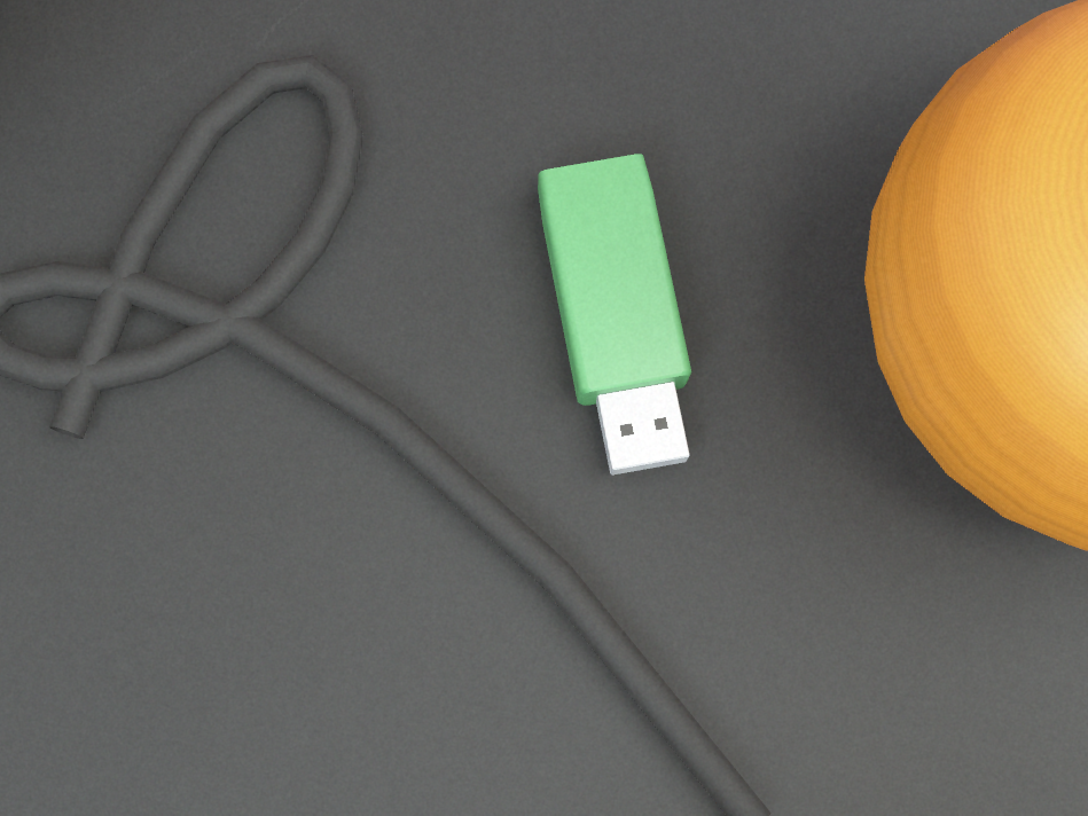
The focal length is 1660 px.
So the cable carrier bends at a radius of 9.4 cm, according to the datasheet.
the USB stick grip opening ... 1.8 cm
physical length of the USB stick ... 4.9 cm
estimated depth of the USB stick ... 25.3 cm
